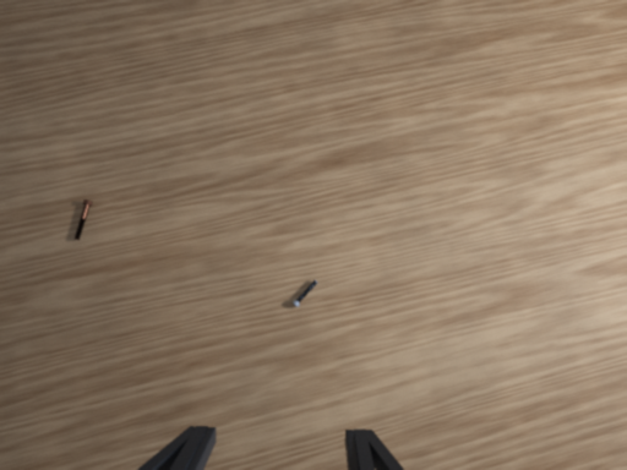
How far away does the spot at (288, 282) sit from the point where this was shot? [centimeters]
That's 34.9 centimetres.

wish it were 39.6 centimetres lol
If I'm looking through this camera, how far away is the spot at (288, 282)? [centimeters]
About 34.9 centimetres from the camera.

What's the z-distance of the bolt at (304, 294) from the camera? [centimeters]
Its depth is about 34.1 centimetres.

